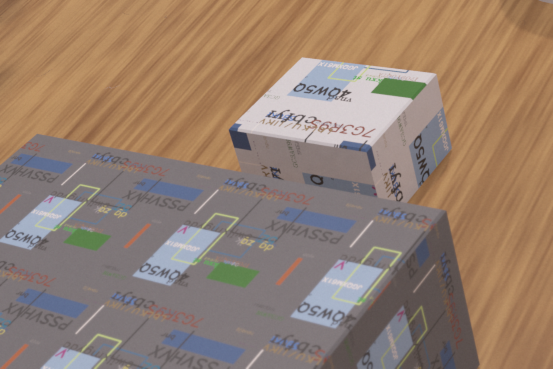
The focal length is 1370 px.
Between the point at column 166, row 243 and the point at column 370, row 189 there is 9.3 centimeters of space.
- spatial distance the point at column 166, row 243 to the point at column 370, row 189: 9.3 centimeters.
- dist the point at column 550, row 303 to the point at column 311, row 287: 9.4 centimeters.
